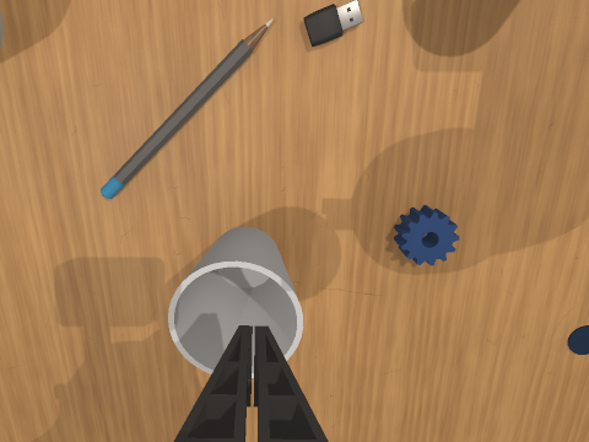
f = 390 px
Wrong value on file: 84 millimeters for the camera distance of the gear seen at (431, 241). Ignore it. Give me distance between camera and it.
256 millimeters from the camera.
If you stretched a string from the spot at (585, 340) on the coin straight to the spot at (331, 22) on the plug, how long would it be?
Looks like 279 millimeters.
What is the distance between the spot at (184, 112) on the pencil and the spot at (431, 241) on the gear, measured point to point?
That's roughly 173 millimeters.
